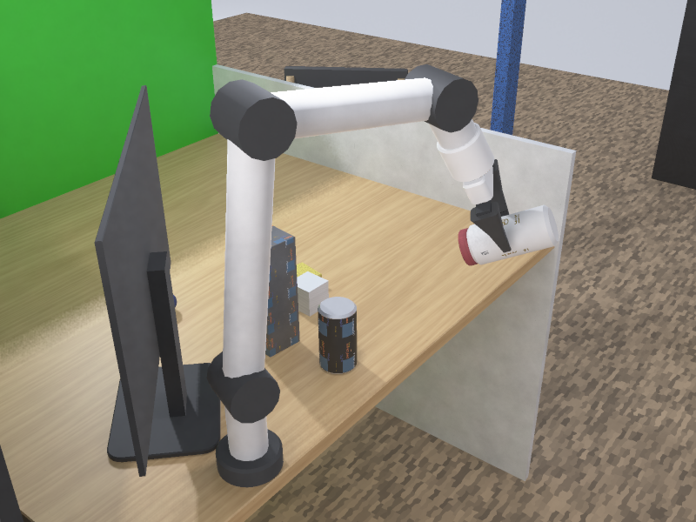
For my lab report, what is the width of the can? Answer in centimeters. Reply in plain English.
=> The can measures 6.3 cm across.
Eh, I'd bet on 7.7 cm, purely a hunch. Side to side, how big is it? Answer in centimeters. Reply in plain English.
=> Edge to edge, the can spans 6.3 cm.
